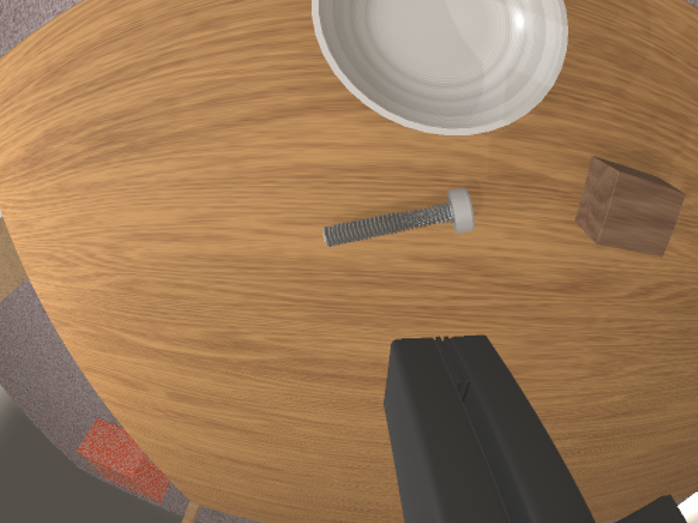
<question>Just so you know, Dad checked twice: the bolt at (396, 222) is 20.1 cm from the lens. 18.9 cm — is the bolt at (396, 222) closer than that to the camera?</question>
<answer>No.</answer>
